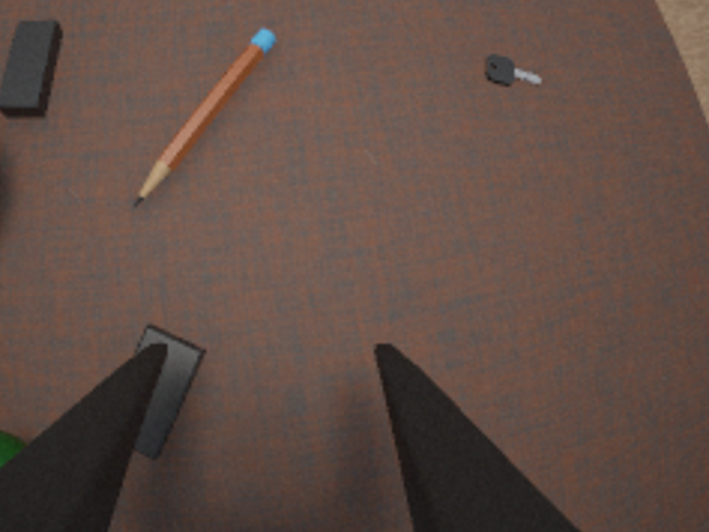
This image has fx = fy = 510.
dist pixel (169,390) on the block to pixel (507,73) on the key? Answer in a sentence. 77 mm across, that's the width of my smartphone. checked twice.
That's roughly 246 mm.
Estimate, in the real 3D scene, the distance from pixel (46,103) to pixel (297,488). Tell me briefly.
Roughly 231 mm.
